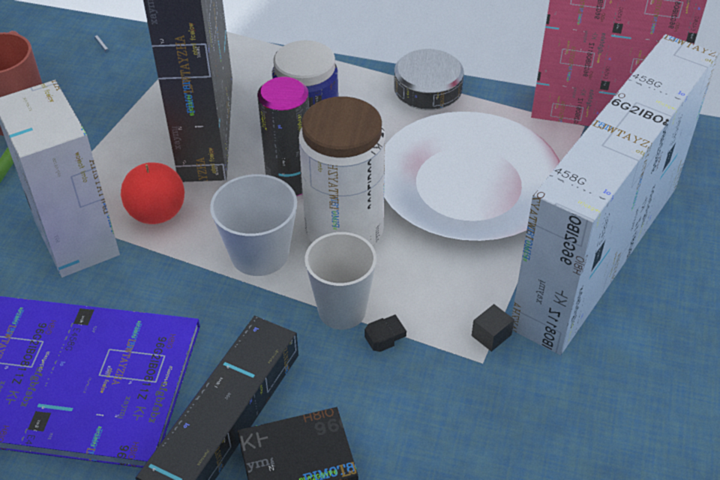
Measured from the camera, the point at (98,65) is 50.2 in away.
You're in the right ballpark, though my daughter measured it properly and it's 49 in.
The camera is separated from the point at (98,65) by 49 in.
